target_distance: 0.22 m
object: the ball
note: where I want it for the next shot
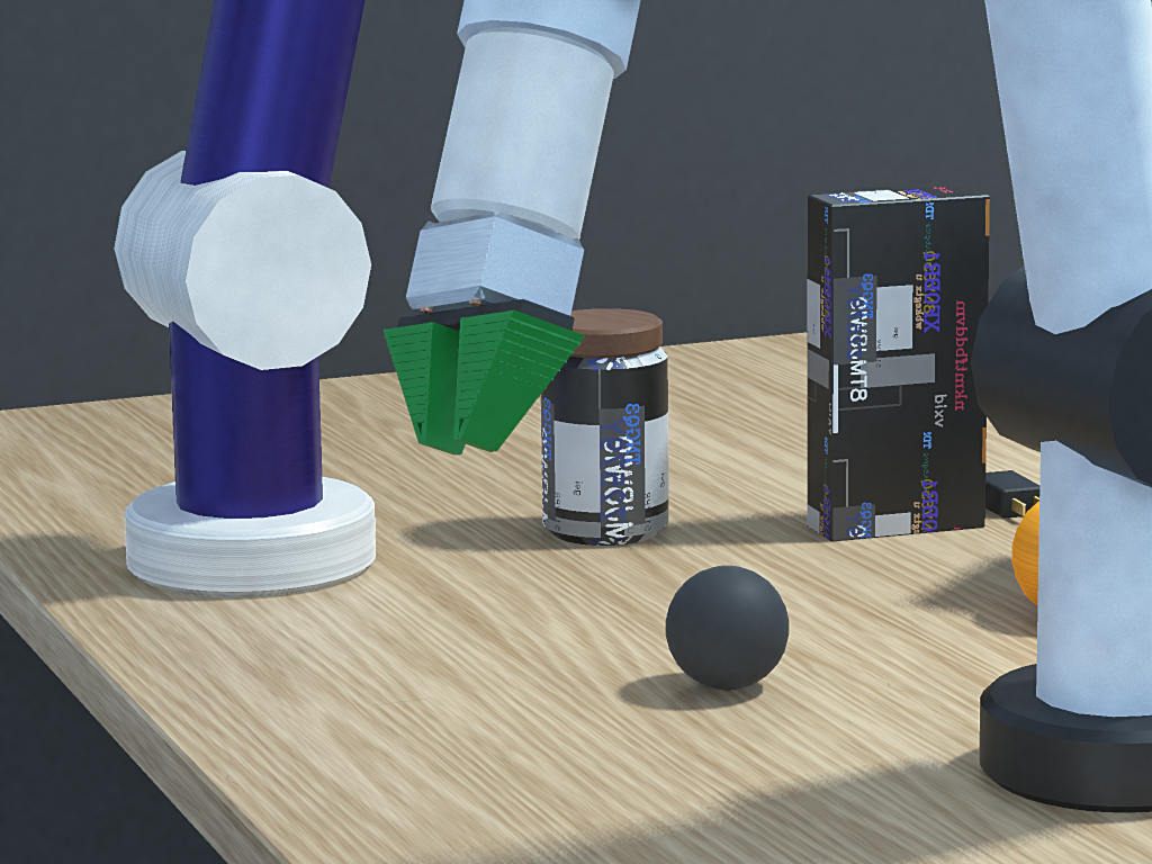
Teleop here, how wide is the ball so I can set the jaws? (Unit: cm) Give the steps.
Distance ≈ 157.3 cm
Edges: (666, 627), (788, 627)
Apparent span = 788 − 666 = 122 px
Focal length ≈ 3470 px
Real span = distance × apparent span ÷ focal length = 157.3 × 122 ÷ 3470 = 5.5 cm
